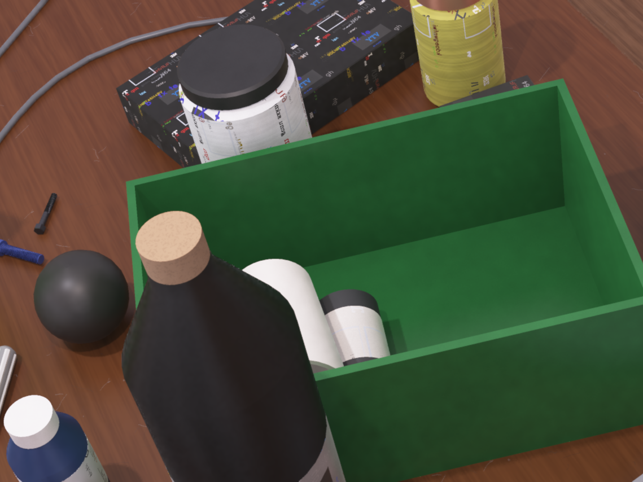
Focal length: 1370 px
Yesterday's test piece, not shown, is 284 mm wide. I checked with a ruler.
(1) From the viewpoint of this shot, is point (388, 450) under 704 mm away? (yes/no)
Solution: no
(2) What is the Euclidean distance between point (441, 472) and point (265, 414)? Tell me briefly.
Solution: The segment joining point (441, 472) and point (265, 414) has a length of 250 mm.
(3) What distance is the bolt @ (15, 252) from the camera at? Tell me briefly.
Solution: Seen from the camera, the bolt @ (15, 252) lies at a depth of 1052 mm.
